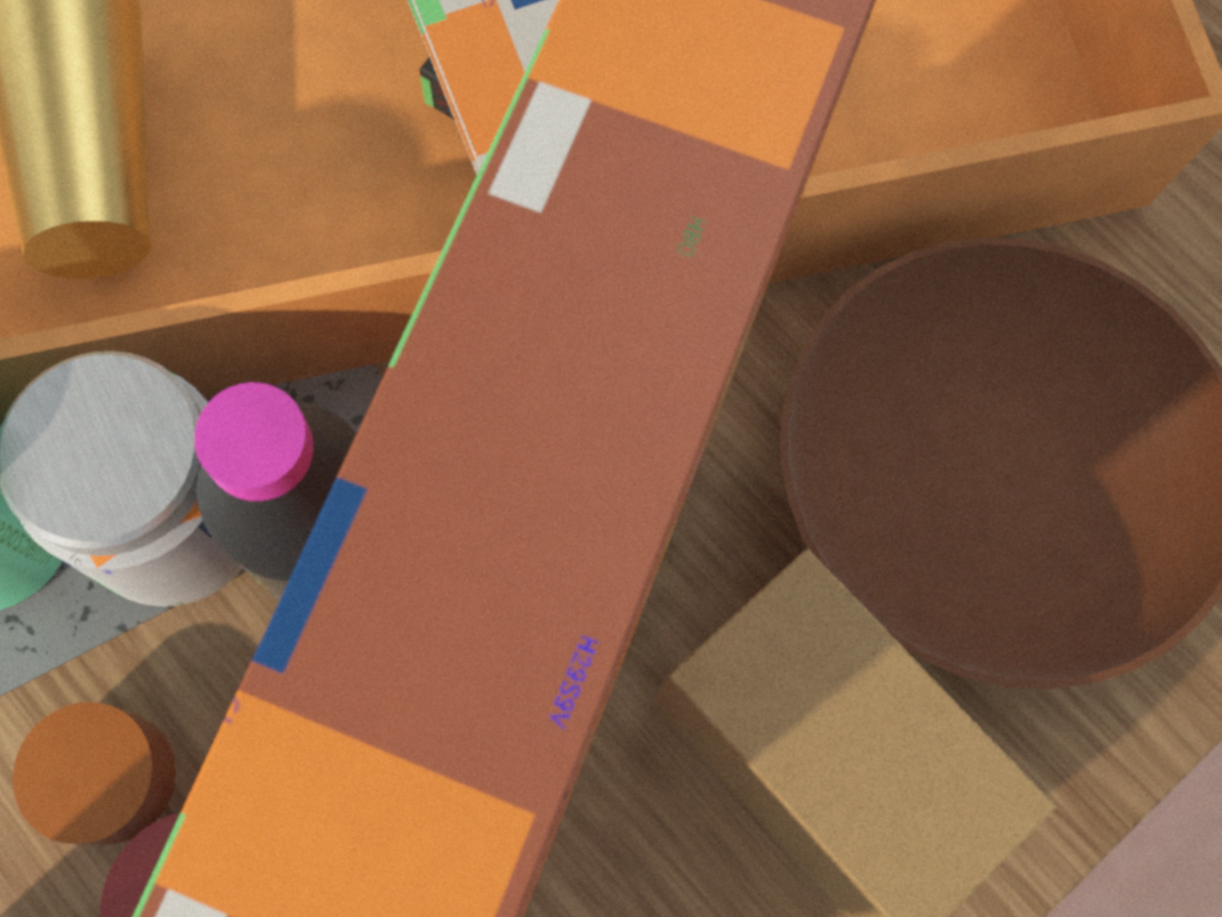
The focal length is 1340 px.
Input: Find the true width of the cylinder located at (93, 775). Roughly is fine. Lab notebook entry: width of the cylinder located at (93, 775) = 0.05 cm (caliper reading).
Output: That 0.05 cm doesn't fit this picture. I'd estimate 0.05 metres.
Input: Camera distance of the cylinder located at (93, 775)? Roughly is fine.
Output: 0.47 metres
